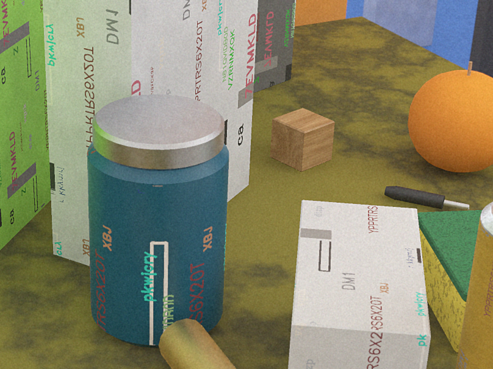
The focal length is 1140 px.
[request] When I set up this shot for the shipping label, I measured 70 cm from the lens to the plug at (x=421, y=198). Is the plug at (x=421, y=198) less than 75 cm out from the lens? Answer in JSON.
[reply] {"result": true}
